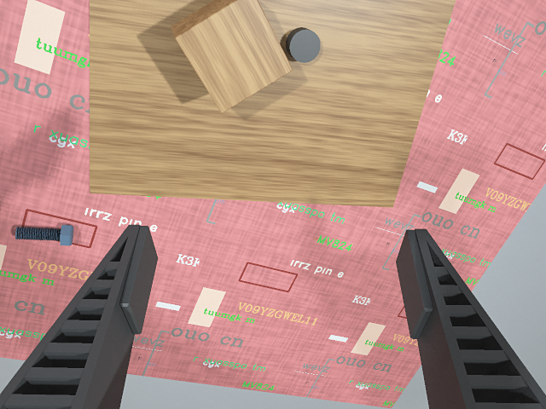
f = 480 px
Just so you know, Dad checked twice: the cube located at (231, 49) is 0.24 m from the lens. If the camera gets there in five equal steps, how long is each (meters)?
Going by the figure you gave, it's 0.048 m.
